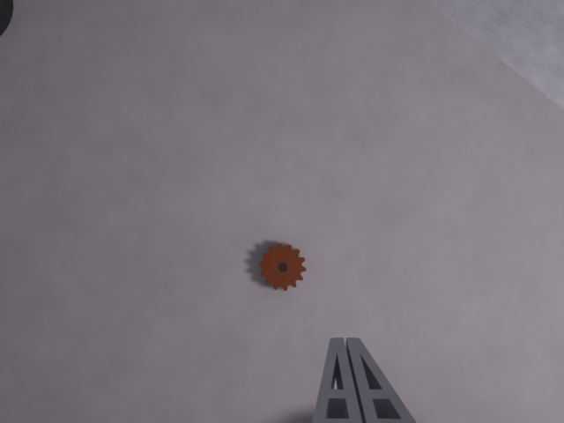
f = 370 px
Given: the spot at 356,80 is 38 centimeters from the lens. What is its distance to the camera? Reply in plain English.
38 centimeters, going by the figure you gave.
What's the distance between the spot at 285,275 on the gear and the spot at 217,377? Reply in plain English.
Straight line: 11.8 centimeters.
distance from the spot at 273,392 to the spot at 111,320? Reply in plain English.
I get 17.1 centimeters.
